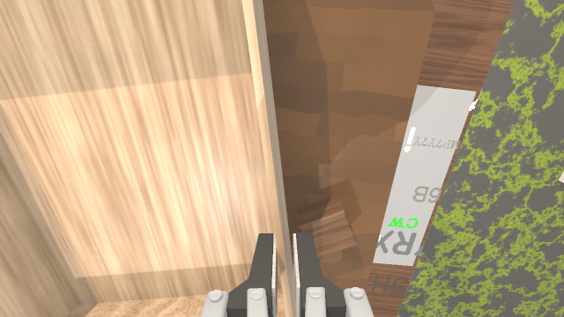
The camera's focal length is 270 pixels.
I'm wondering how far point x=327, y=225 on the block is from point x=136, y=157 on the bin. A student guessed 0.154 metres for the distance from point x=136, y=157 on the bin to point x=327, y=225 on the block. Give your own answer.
About 0.136 metres
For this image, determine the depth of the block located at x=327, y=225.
About 0.177 metres
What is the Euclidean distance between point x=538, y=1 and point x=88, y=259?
About 1.25 metres
